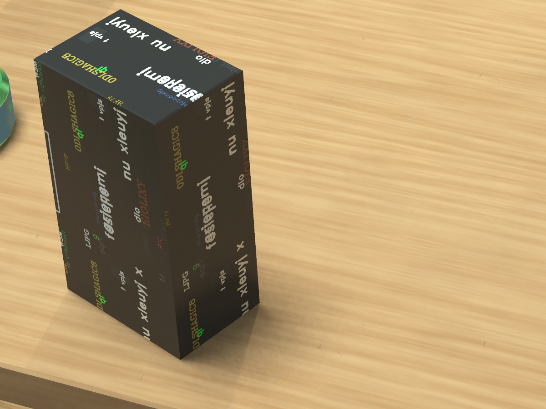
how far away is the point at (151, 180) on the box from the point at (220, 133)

4.5 cm.

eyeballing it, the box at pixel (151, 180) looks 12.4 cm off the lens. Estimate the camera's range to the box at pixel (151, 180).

103 cm.

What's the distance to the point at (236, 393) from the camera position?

107.7 cm.

